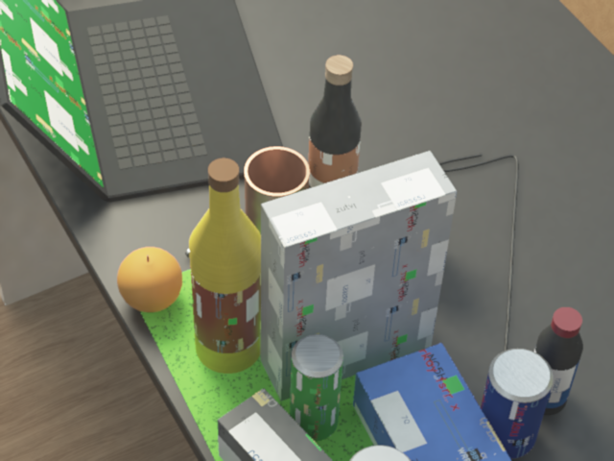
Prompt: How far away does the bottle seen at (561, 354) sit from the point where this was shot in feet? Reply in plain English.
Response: Measured from the camera, the bottle seen at (561, 354) is 4.8 feet away.

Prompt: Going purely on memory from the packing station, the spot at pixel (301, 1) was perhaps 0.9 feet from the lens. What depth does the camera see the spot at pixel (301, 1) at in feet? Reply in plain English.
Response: Measured from the camera, the spot at pixel (301, 1) is 6.5 feet away.

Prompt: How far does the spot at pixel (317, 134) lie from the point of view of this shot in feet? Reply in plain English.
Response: Seen from the camera, the spot at pixel (317, 134) lies at a depth of 5.3 feet.

